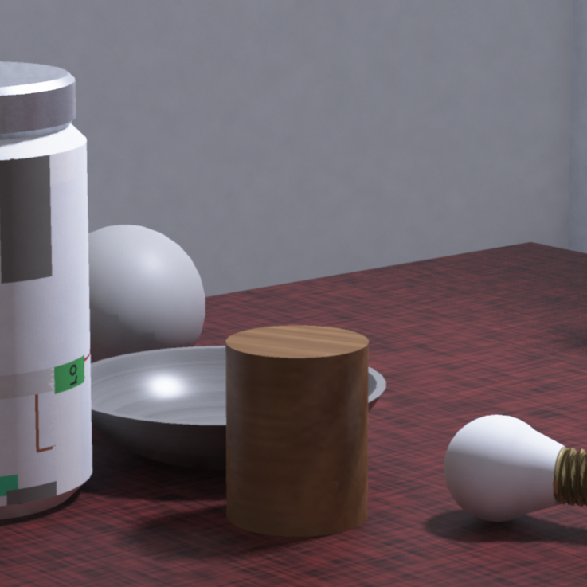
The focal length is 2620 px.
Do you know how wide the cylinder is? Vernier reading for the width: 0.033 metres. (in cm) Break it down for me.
Actual span = 3.3 cm (from the question)
No estimate is needed, so the answer is 3.3 cm.
